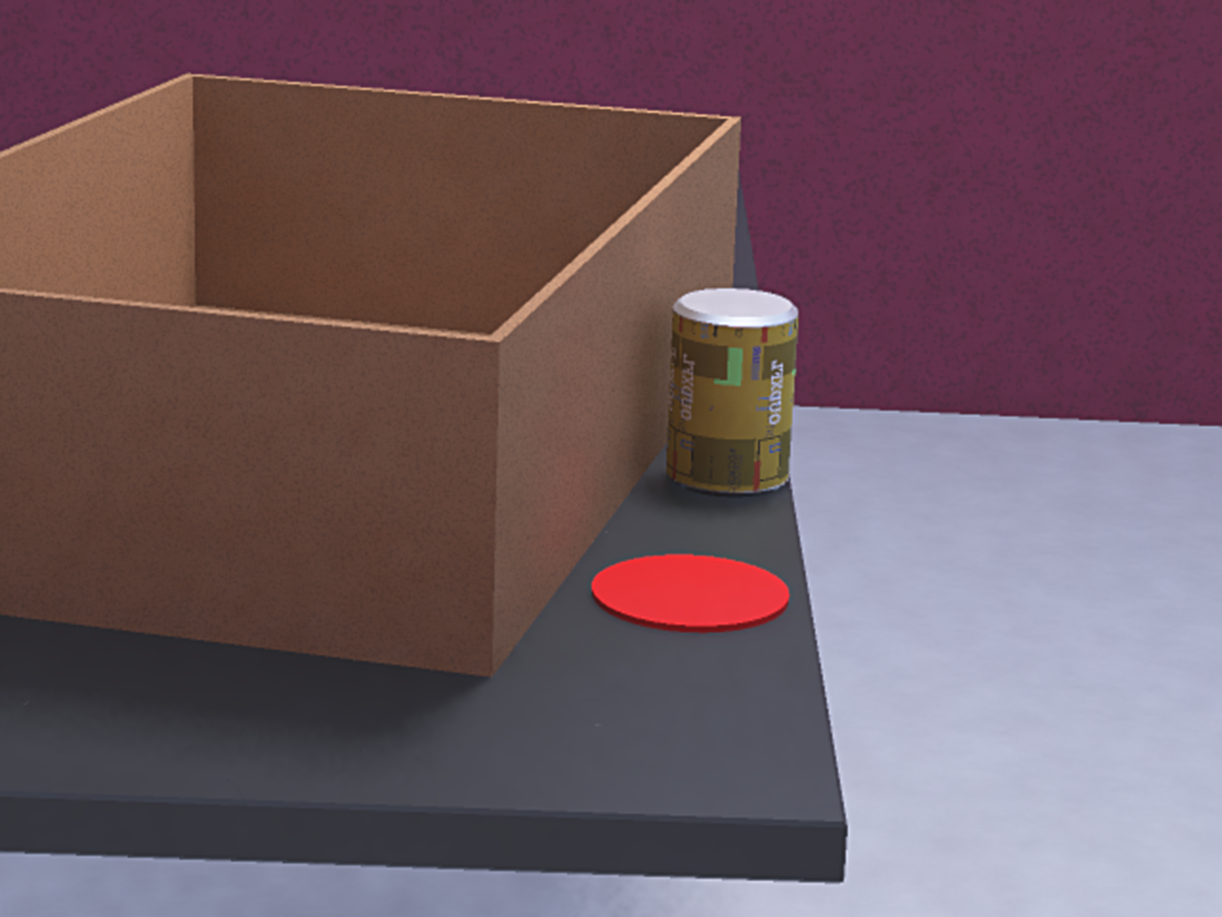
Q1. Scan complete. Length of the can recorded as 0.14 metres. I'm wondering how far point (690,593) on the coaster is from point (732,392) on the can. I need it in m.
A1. about 0.2 metres

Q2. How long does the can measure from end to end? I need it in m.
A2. 0.14 metres

